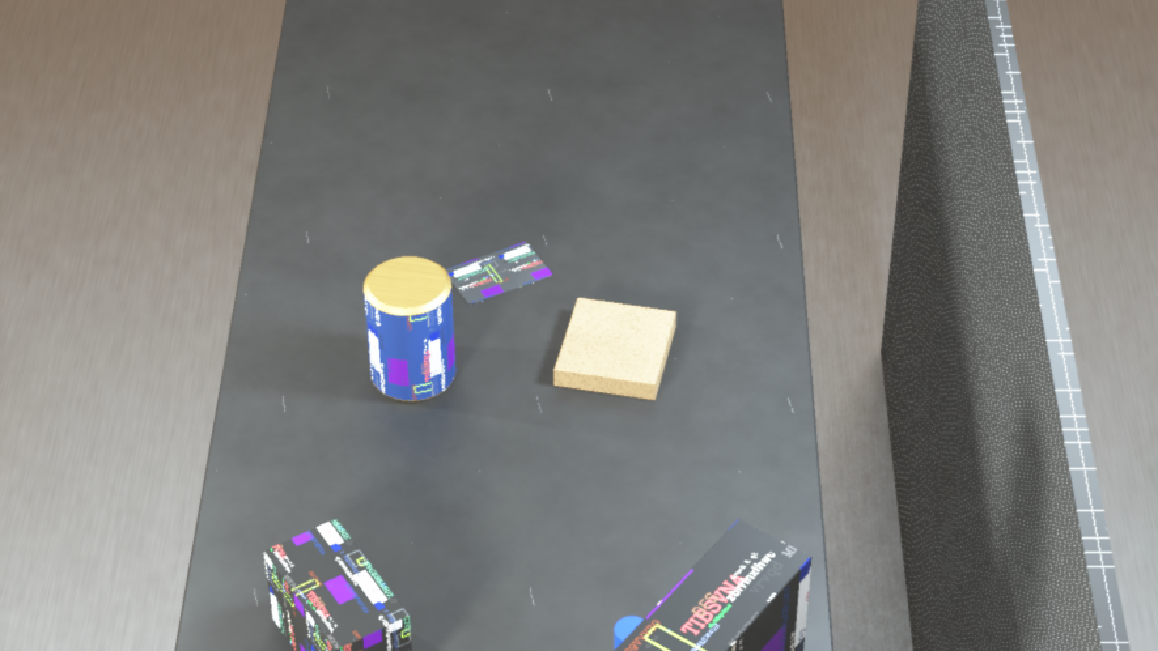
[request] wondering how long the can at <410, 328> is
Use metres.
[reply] 0.13 metres
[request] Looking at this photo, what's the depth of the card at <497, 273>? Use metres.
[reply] 2.3 metres
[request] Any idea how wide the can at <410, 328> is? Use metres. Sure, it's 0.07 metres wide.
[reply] 0.07 metres
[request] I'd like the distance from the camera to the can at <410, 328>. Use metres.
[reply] 2.05 metres
